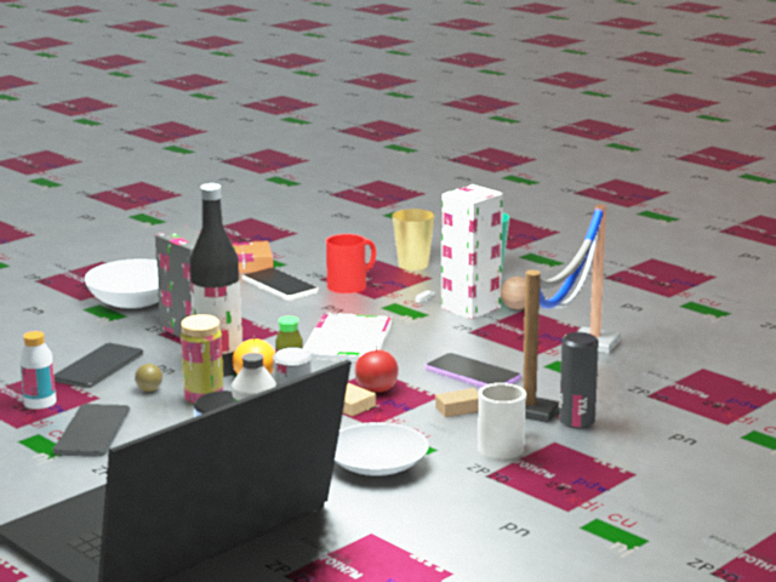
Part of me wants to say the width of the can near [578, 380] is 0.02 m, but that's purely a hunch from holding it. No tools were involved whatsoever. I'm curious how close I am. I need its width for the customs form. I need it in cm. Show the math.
Depth: about 230.8 cm
Edges: (560, 379), (596, 380)
Apparent size = sqrt((596 - 560)^2 + (380 - 379)^2) = 36 px
Focal length: about 1600 px
Actual size = depth * apparent size / focal length = 230.8 * 36 / 1600 = 5.2 cm
